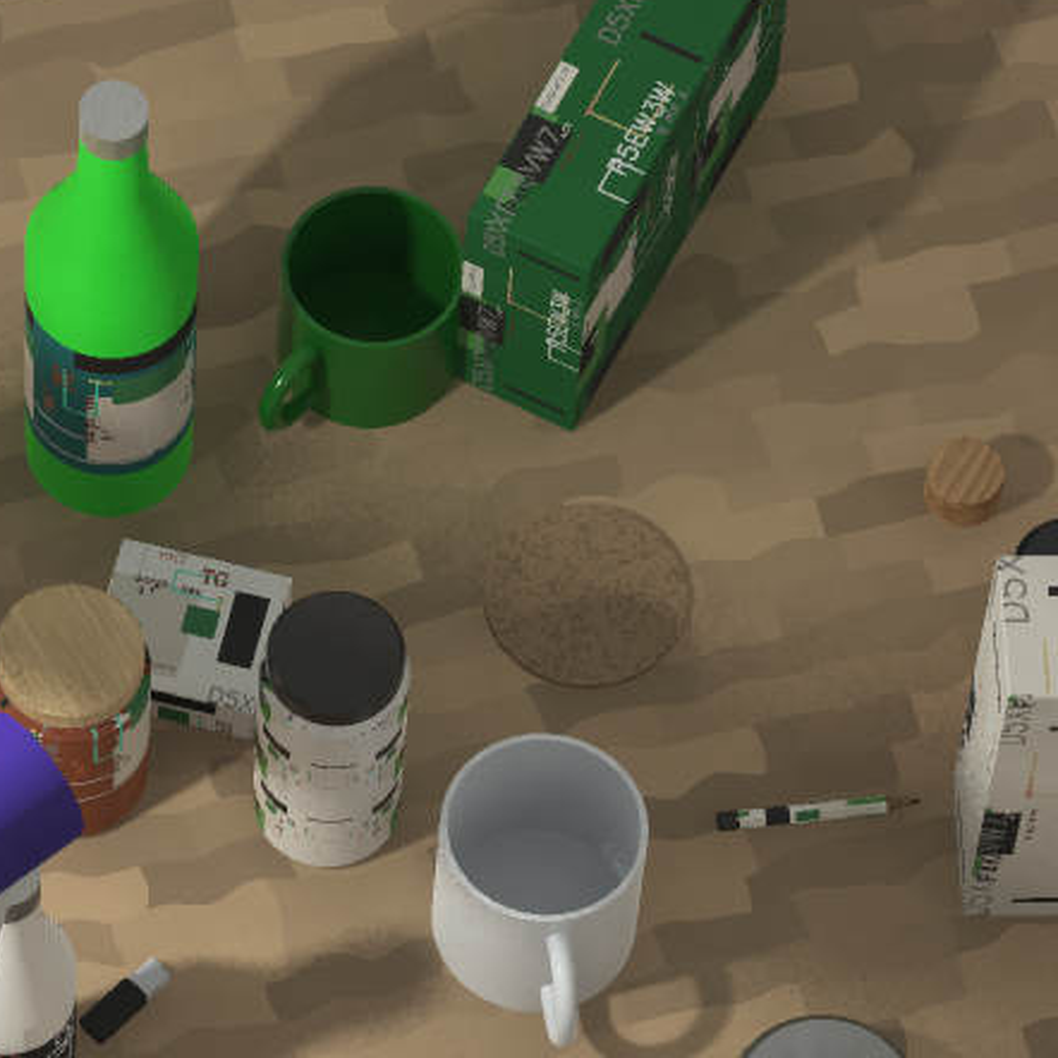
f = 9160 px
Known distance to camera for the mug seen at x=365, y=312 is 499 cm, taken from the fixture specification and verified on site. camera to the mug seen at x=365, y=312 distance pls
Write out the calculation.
Depth ~ 499.0 cm (given)
No estimate is needed, so the answer is 499.0 cm.
